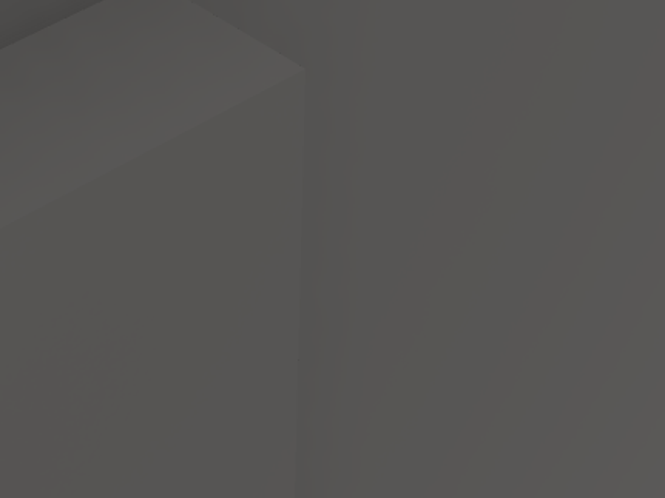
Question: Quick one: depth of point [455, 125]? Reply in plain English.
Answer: The z-distance from the camera to point [455, 125] is 38.5 cm.

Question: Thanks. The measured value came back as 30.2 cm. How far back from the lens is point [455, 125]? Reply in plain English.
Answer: Point [455, 125] sits 30.2 cm from the camera.

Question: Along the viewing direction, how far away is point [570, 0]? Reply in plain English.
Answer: The distance from the camera to point [570, 0] is 30.7 cm.

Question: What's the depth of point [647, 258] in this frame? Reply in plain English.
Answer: The camera is separated from point [647, 258] by 34.4 cm.

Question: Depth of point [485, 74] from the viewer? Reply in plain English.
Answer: Point [485, 74] has a depth from the camera of 30.2 cm.

